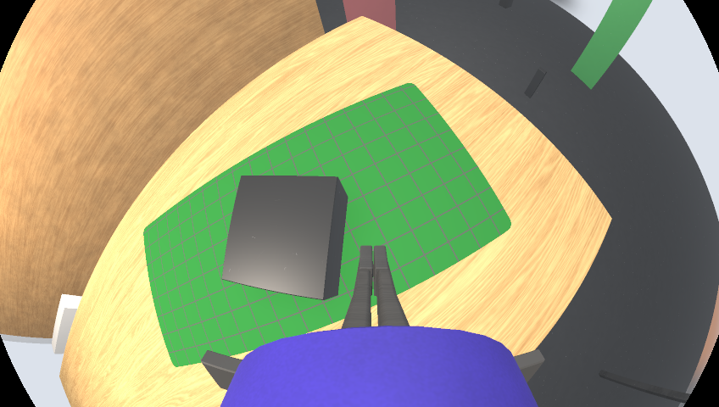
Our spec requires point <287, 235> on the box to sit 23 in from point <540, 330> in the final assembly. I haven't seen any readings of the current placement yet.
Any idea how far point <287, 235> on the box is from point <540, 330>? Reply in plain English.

The direct distance between point <287, 235> on the box and point <540, 330> works out to 12.1 in.

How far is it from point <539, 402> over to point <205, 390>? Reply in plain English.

The direct distance between point <539, 402> and point <205, 390> works out to 63.2 in.

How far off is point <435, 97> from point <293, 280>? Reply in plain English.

In the real scene, point <293, 280> and point <435, 97> are separated by 11.7 in, point to point.

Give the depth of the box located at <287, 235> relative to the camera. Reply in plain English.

Measured from the camera, the box located at <287, 235> is 8.1 in away.

